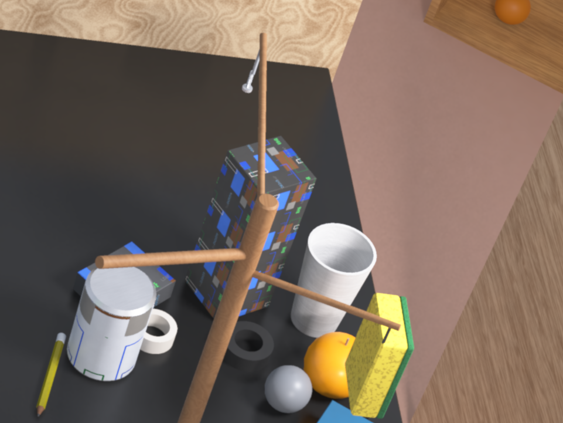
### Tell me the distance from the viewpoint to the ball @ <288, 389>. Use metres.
2.15 m

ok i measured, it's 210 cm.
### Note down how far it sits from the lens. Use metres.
2.1 m

